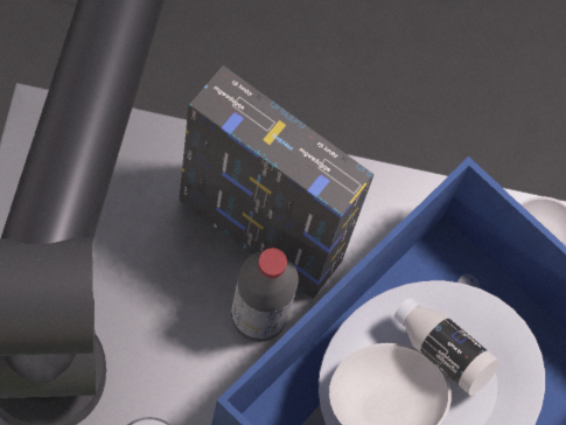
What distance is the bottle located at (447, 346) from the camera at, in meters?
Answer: 1.98 metres
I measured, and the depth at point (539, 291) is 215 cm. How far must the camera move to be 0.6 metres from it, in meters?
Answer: 1.55 metres
